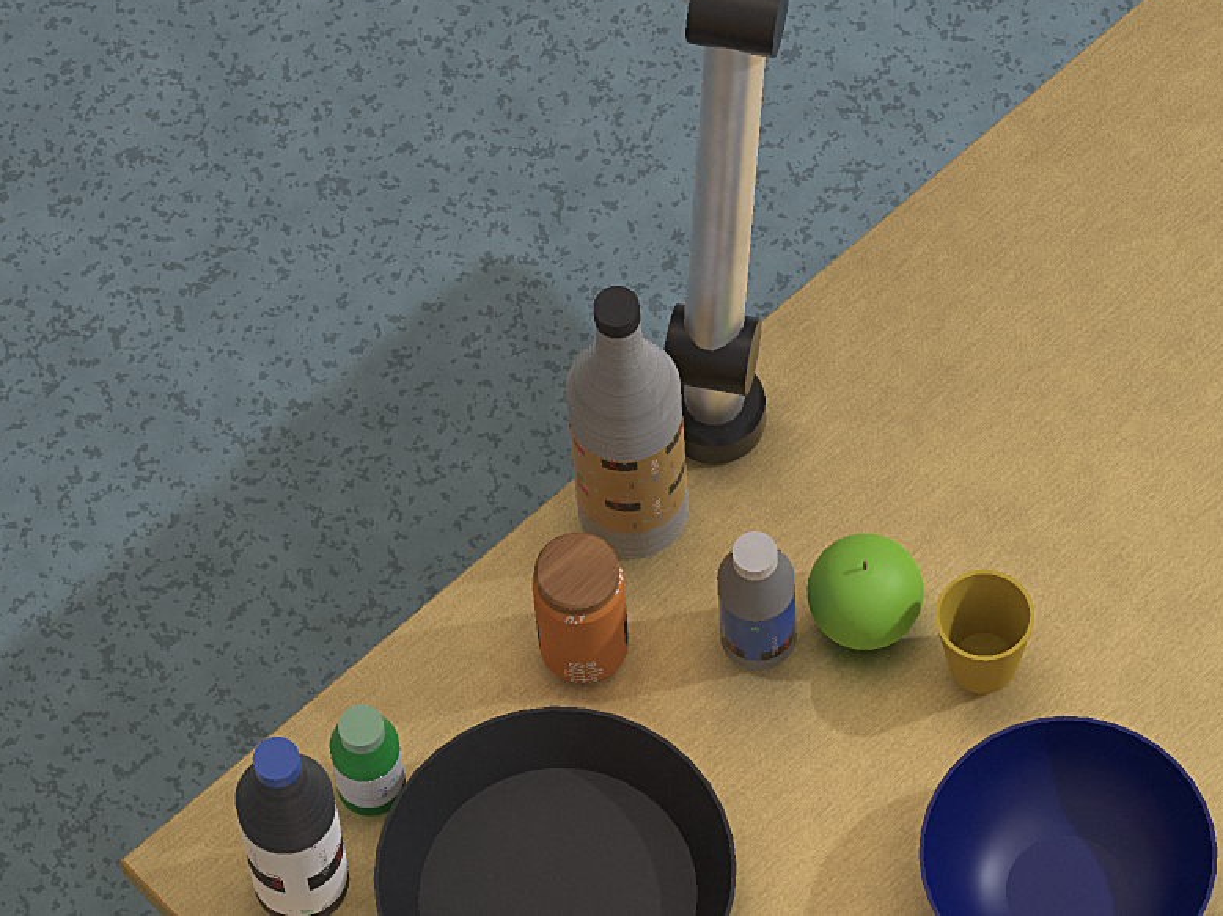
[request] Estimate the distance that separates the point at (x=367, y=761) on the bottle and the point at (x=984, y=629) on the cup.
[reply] Going straight from the point at (x=367, y=761) on the bottle to the point at (x=984, y=629) on the cup covers 0.44 m.
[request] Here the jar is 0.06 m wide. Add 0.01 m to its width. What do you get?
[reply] Going by the figure you gave, it's 0.07 m.
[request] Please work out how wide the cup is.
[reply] The width across the cup works out to 0.06 m.
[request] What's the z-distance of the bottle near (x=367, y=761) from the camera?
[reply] The bottle near (x=367, y=761) is at a depth of 4.32 m.
